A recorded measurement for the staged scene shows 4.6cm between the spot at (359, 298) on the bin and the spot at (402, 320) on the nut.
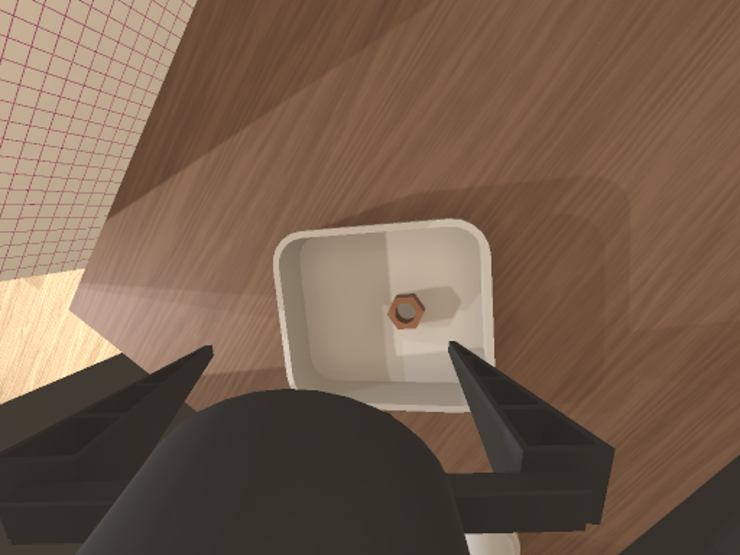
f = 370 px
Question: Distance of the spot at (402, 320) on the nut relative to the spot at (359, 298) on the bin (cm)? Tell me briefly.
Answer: Straight line: 4.6cm.

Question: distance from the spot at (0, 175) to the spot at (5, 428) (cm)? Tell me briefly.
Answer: Straight line: 29cm.

